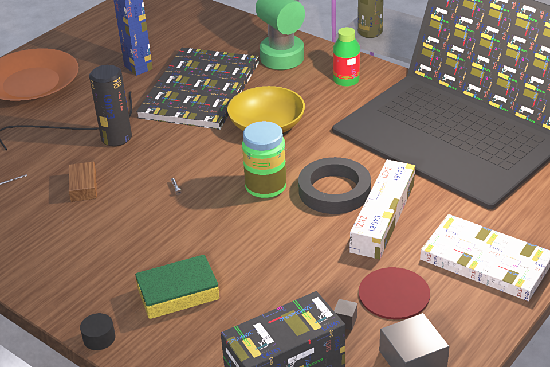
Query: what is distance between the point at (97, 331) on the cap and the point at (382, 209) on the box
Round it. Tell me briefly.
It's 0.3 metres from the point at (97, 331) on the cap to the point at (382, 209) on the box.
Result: Straight line: 0.3 metres.
